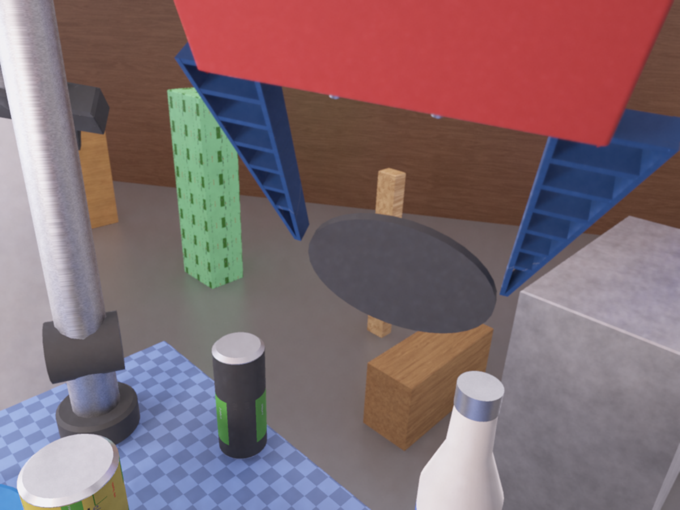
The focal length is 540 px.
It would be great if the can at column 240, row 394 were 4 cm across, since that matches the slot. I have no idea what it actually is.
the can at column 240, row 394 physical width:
5 cm
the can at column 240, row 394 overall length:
14 cm
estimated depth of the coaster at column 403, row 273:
28 cm
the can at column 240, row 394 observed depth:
54 cm
